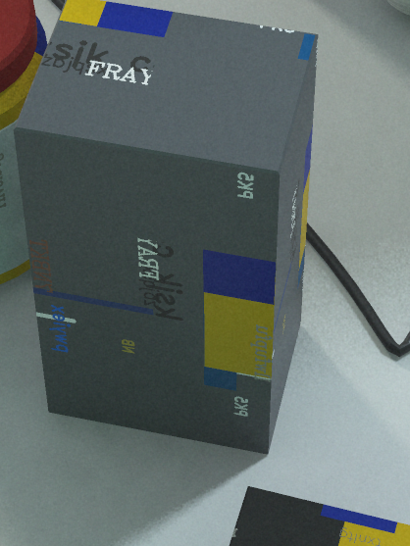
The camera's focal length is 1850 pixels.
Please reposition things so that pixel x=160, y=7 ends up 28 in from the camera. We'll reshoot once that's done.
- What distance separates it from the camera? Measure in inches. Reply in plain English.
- Approximately 35.1 in.
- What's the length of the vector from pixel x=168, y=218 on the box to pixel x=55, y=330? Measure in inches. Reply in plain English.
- Around 3.6 in.
